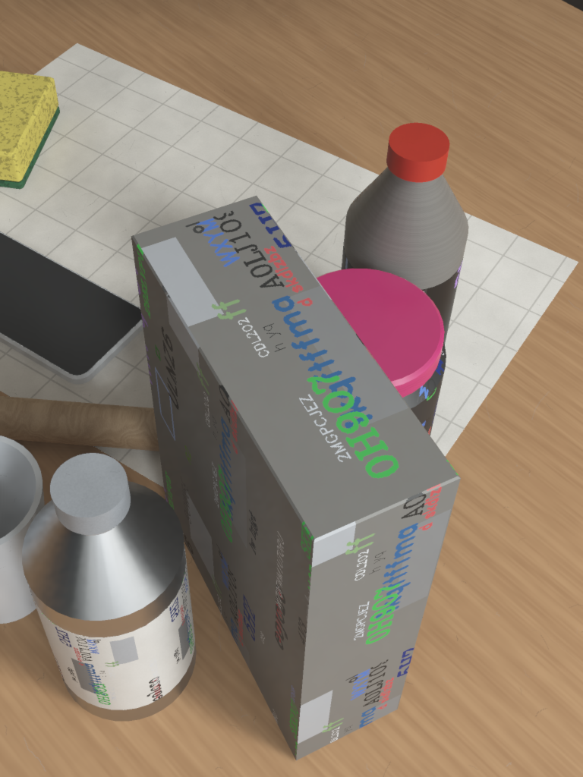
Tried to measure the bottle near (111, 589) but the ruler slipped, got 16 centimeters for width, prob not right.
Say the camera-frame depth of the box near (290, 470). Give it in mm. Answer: 357 mm or so.
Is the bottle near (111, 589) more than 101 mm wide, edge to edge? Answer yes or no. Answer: No
